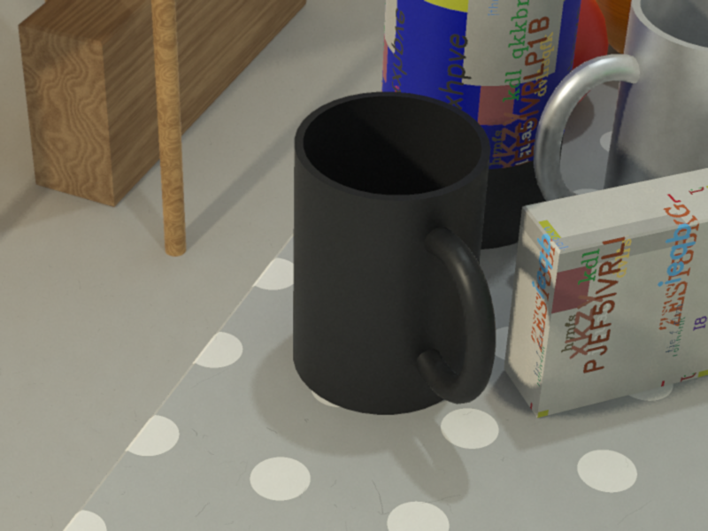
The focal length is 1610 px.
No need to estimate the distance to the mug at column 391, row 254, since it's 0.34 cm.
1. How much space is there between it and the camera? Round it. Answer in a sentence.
I think there's been a mix-up: it looks like 54 cm, not 0.34 cm.
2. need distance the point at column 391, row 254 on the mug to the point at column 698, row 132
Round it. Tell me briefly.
Somewhere around 14 cm.
